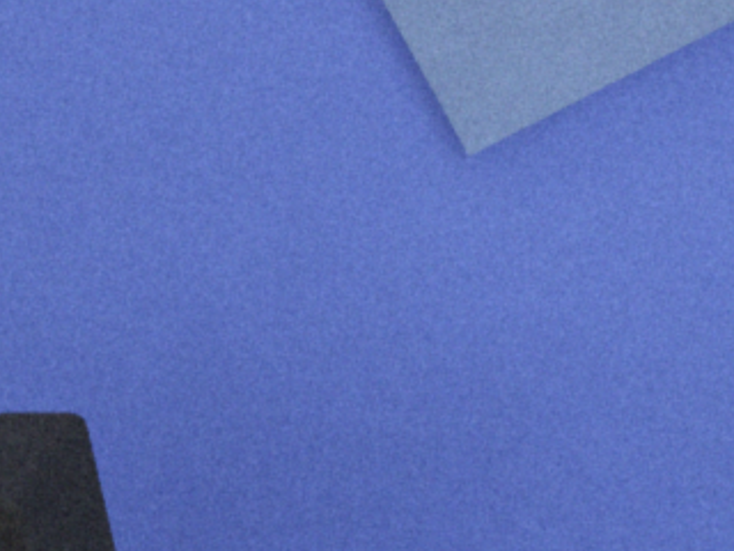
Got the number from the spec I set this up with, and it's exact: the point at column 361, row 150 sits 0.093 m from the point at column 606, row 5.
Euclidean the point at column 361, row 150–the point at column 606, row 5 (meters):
0.093
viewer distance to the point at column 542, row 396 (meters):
0.353
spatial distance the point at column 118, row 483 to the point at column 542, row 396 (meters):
0.175
